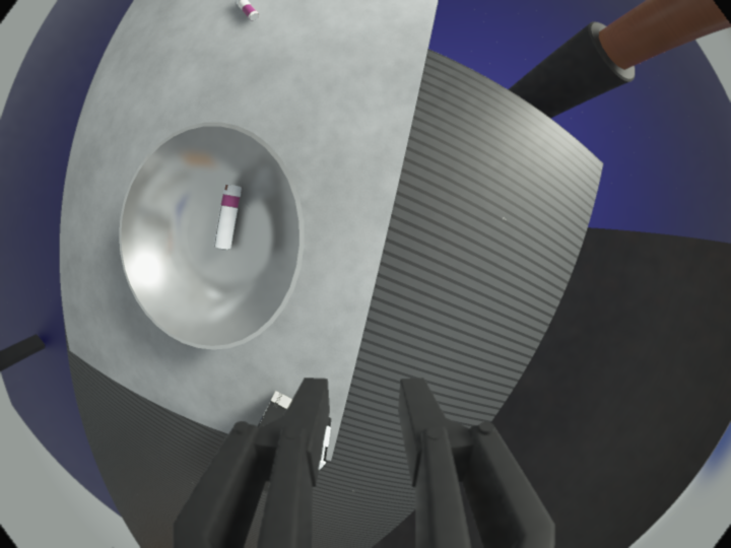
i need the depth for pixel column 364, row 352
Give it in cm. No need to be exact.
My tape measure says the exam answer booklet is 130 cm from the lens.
approx. 23 cm
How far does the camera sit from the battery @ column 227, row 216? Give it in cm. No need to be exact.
approx. 19 cm
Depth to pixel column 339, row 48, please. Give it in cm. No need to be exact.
approx. 18 cm
